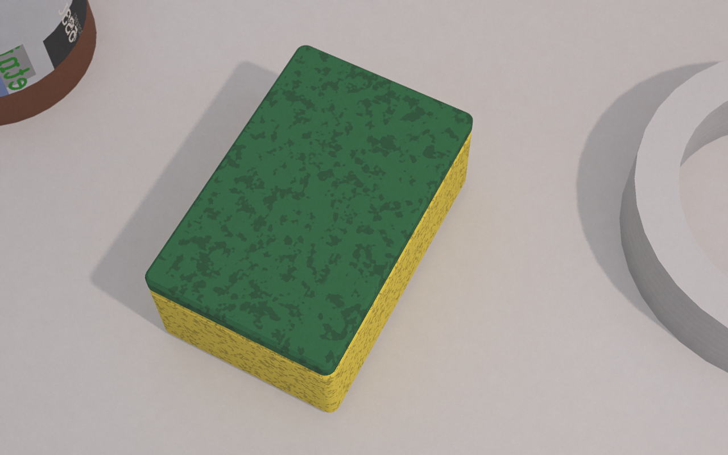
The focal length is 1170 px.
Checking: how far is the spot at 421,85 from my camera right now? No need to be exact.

about 38 centimeters

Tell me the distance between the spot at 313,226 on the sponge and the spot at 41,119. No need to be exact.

about 11 centimeters

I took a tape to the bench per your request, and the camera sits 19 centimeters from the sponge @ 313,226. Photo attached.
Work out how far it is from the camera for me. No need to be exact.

19 centimeters

